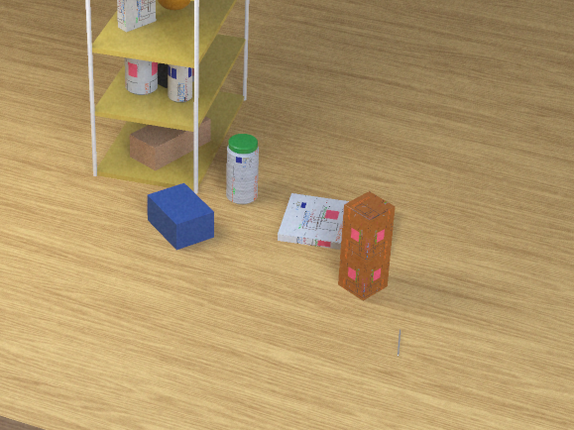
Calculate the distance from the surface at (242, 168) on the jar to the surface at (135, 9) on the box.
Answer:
Roughly 41 cm.
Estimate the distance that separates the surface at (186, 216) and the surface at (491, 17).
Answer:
Roughly 131 cm.
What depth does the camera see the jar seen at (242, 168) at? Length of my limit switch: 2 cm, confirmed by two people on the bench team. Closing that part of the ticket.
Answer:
Roughly 320 cm.
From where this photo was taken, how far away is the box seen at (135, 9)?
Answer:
Roughly 319 cm.
